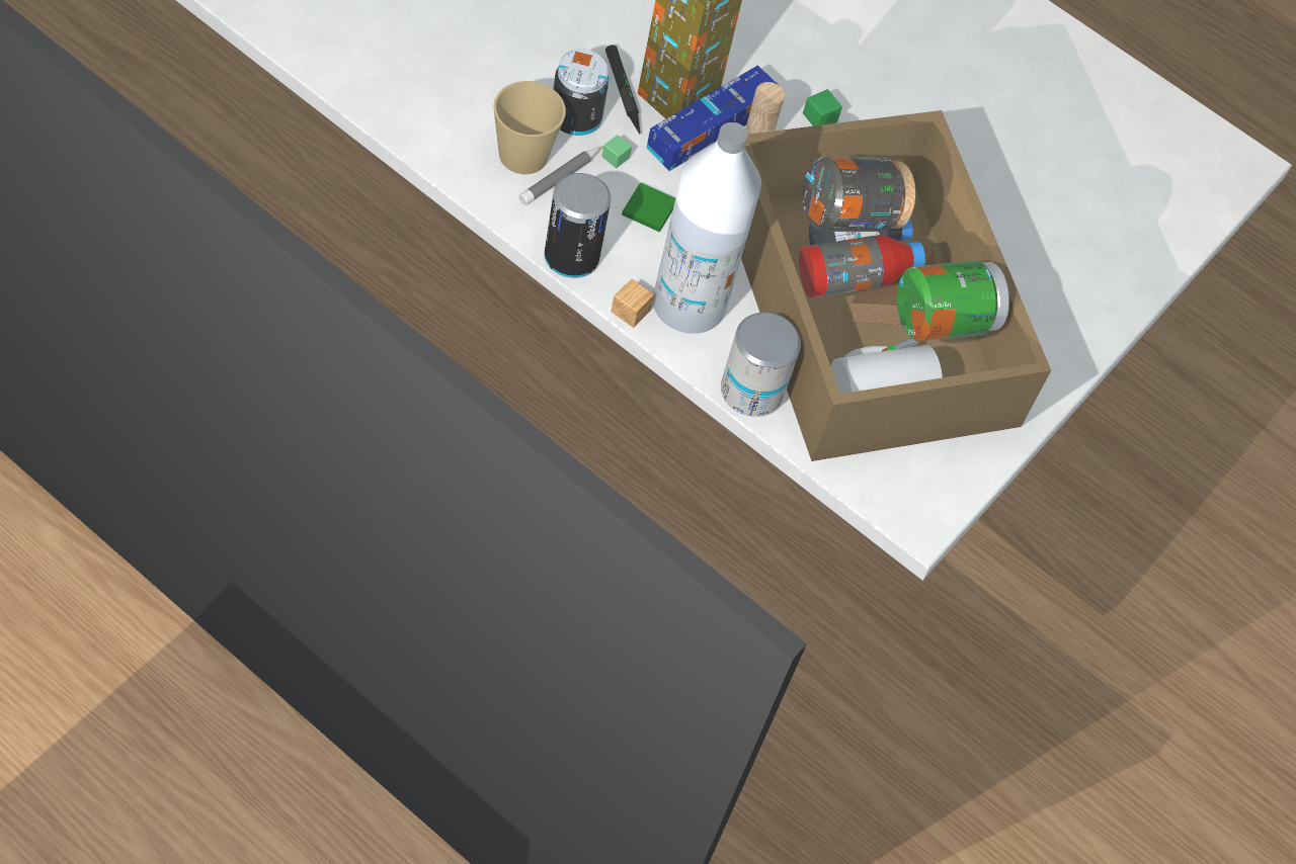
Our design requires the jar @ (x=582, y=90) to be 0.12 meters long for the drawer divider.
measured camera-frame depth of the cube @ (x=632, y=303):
2.44 meters
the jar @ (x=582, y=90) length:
0.1 meters
